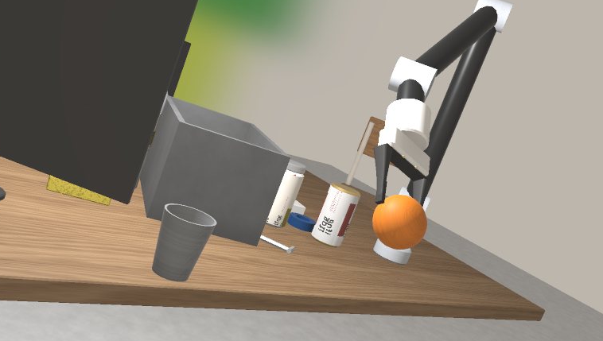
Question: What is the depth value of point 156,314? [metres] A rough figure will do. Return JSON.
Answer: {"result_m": 2.15}

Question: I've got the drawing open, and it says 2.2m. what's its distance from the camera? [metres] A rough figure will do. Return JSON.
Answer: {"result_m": 2.2}

